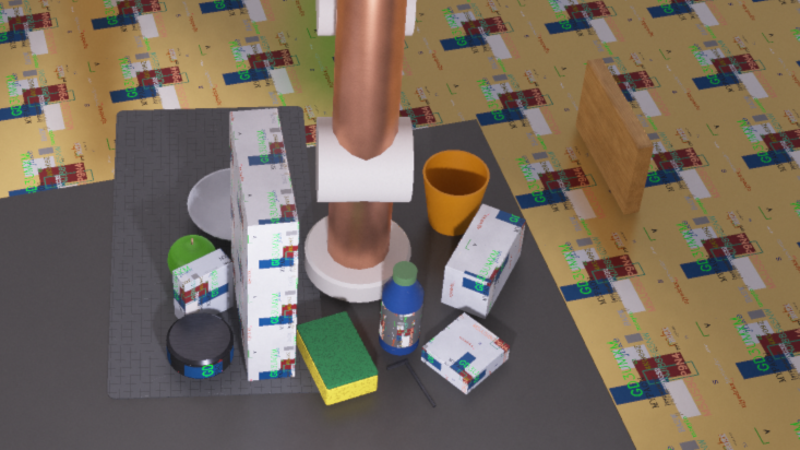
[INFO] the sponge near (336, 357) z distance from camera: 208 centimeters
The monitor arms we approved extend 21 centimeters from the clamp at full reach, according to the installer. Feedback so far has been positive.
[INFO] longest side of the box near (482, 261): 14 centimeters
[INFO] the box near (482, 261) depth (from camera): 215 centimeters
